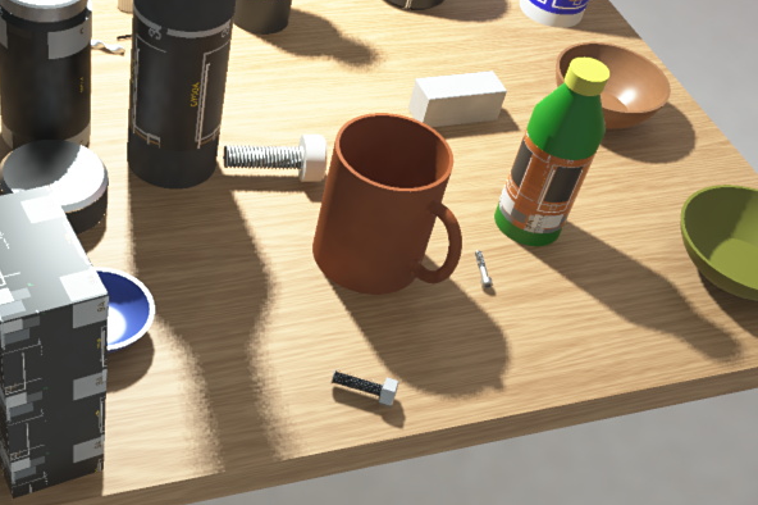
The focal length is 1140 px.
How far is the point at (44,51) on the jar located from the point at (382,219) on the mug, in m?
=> 0.284 m
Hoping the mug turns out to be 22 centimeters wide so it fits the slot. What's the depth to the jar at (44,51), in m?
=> 0.856 m
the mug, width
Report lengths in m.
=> 0.103 m
